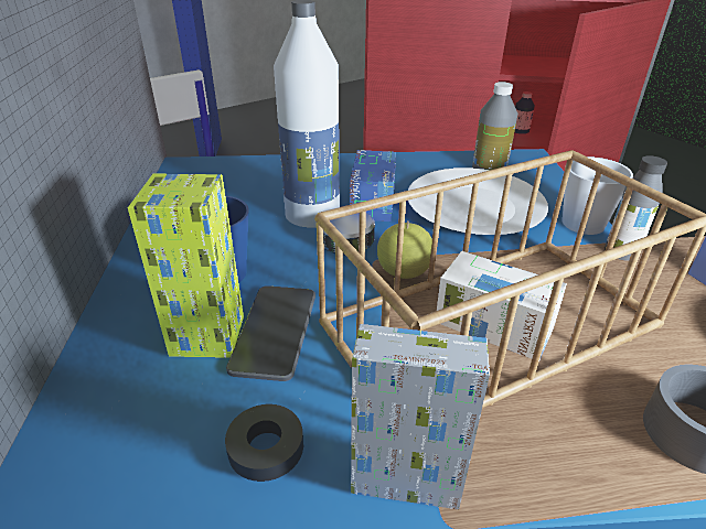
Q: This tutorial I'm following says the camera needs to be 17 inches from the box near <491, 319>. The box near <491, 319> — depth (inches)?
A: approximately 23 inches
